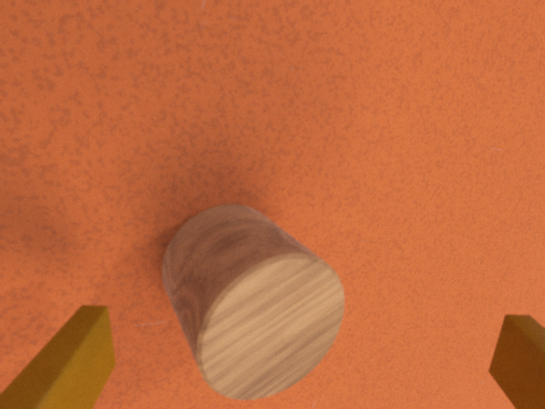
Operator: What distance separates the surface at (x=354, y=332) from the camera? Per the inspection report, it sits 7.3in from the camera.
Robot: 7.3in
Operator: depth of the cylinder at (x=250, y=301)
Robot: 3.6in
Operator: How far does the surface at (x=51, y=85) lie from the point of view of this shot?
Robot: 3.8in
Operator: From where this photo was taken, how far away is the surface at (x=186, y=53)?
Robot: 4.3in
